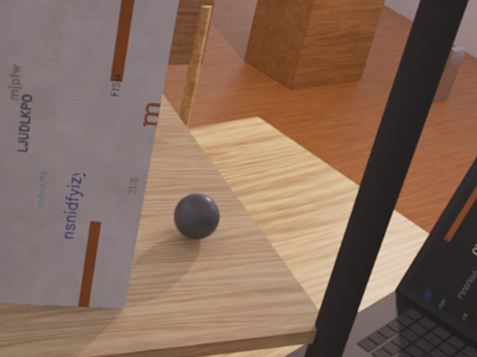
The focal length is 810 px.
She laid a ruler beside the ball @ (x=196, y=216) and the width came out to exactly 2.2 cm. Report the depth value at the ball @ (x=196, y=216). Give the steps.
Actual size ≈ 2.2 cm (given)
Endpoints: (174, 216), (219, 216)
Size in pixels = 219 - 174 = 45 px
Depth = focal length × actual size / size in pixels = 810 × 2.2 / 45 = 39.6 cm
